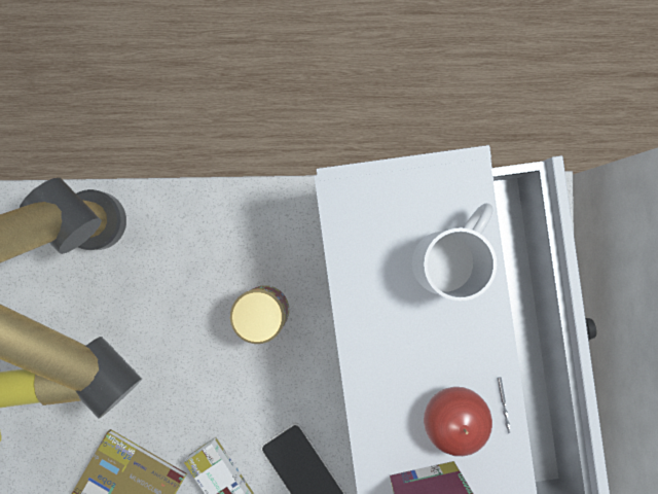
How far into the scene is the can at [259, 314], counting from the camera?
Roughly 32.8 in.
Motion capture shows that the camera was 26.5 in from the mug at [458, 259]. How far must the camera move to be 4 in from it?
Going by the figure you gave, it's 22.5 in.
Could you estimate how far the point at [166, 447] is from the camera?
37 in from the camera.
